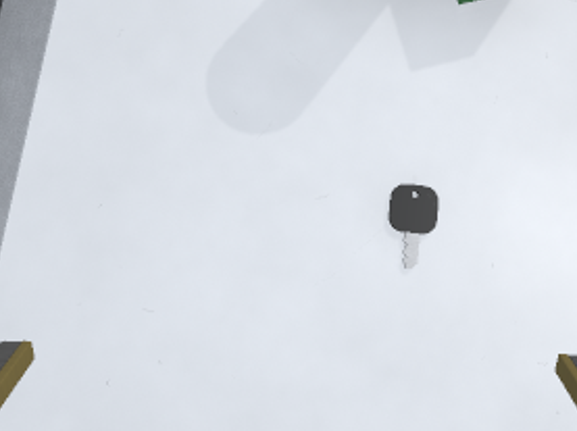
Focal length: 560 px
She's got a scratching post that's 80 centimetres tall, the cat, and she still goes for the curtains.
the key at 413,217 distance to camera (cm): 29
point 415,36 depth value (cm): 31
